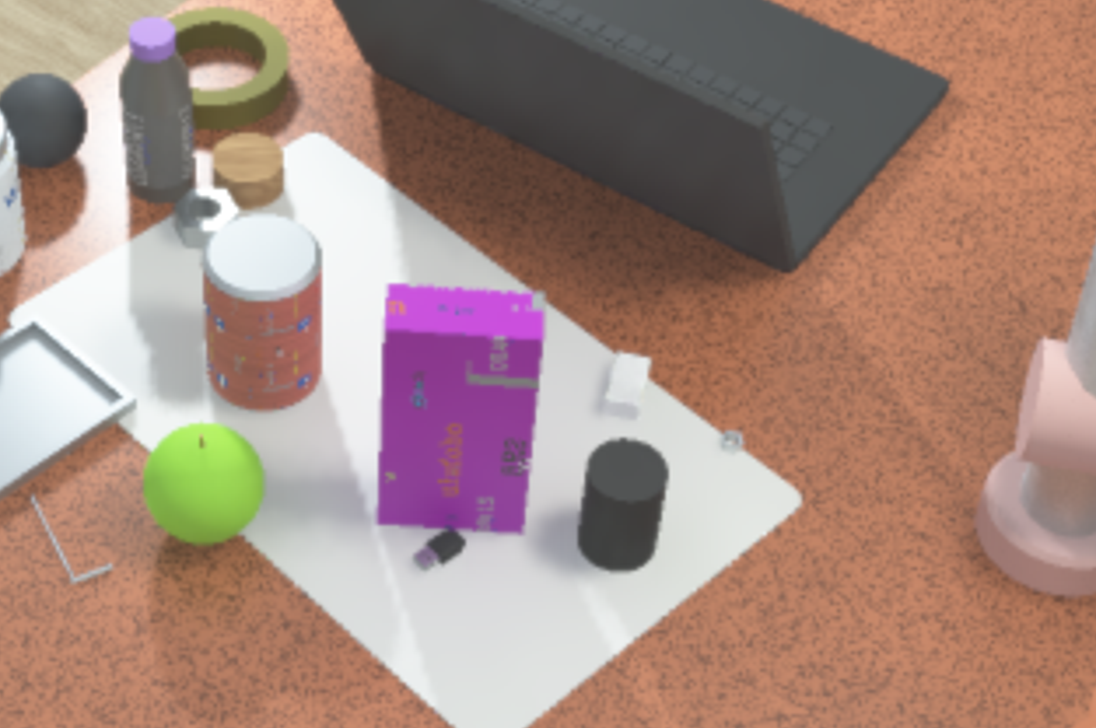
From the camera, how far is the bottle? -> About 1.55 metres
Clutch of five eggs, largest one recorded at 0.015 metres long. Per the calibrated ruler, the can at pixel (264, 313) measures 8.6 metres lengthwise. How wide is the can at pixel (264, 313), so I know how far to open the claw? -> About 0.07 metres
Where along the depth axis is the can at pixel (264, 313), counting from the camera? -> About 1.41 metres
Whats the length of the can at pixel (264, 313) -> It looks closer to 0.13 metres, so I'd double-check that 8.6 metres.
